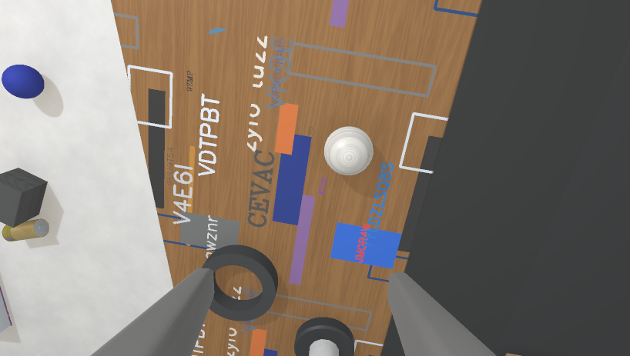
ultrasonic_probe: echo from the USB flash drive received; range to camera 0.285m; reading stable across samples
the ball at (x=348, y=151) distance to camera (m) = 0.378
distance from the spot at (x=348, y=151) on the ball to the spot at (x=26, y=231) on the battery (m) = 0.458
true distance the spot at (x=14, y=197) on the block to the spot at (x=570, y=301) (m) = 1.787
